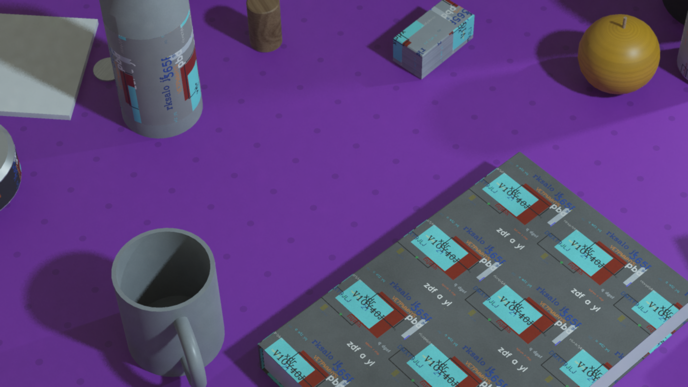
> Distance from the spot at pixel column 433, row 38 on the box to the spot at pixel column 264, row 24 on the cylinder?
It comes to 13.3 cm.
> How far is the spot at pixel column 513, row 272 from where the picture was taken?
100.1 cm.
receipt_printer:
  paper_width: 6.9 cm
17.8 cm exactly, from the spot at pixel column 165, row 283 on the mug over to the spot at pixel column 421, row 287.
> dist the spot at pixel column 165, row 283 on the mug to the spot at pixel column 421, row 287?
I get 17.8 cm.
